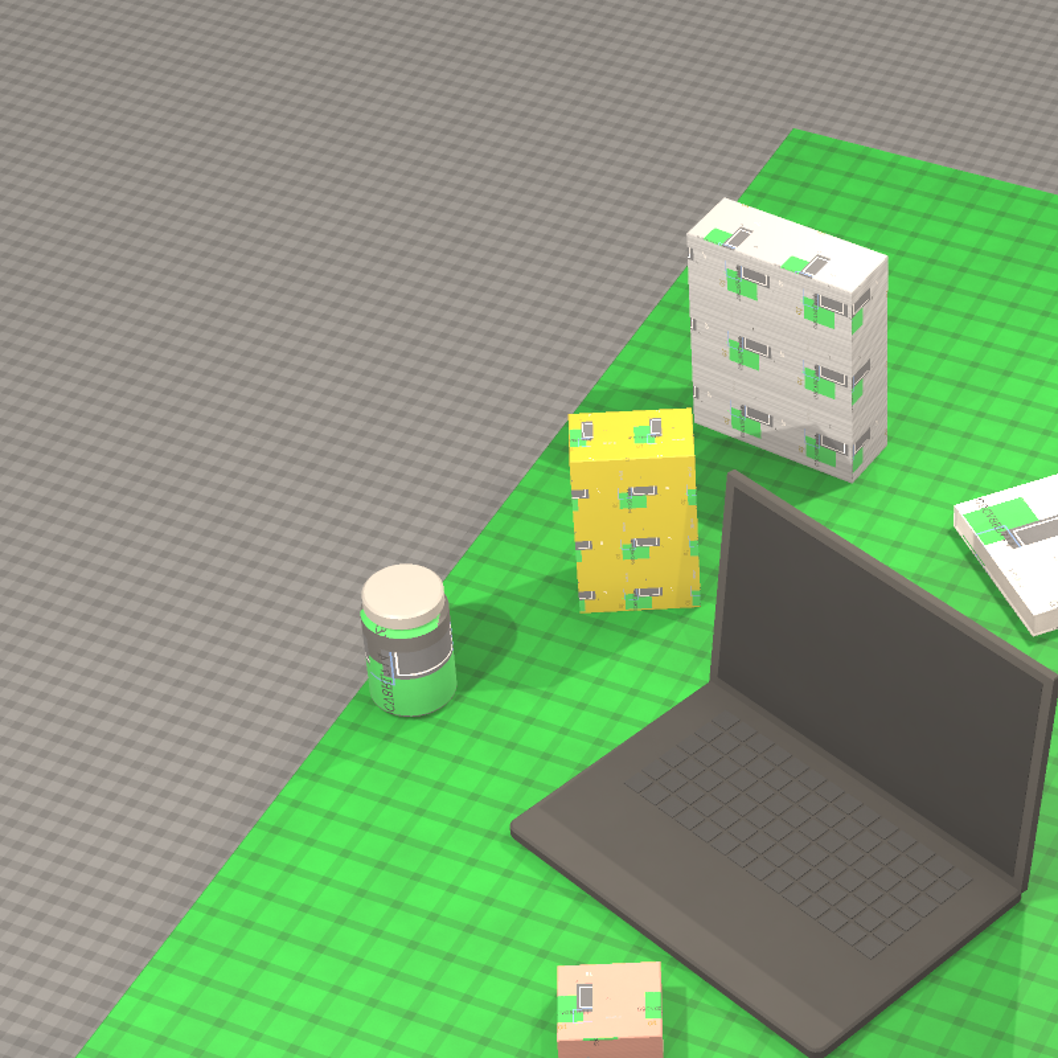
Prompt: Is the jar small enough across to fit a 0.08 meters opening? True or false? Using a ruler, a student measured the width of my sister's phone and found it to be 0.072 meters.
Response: true

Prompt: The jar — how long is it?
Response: 0.12 meters

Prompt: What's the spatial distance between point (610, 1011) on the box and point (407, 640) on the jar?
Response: 0.37 meters

